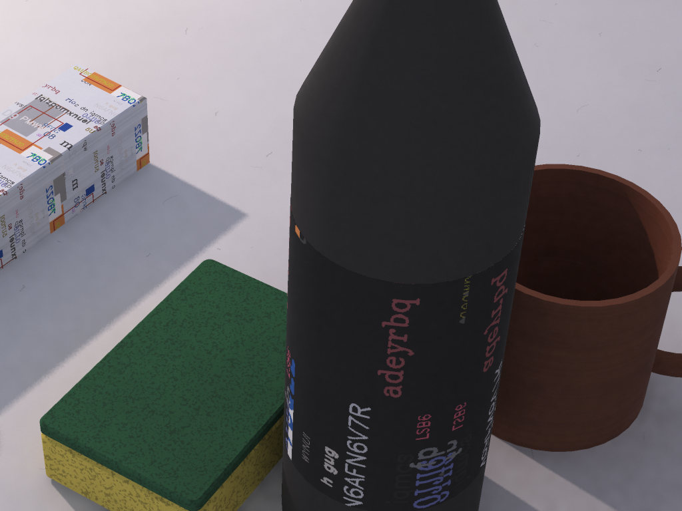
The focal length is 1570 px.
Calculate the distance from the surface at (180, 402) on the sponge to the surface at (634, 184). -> ~0.2 meters
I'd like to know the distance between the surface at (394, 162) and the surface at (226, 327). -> ~0.195 meters
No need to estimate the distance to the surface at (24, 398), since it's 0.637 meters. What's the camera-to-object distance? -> 0.637 meters
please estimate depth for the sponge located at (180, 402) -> ~0.596 meters
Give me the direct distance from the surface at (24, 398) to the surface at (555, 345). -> ~0.216 meters
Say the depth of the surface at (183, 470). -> ~0.571 meters
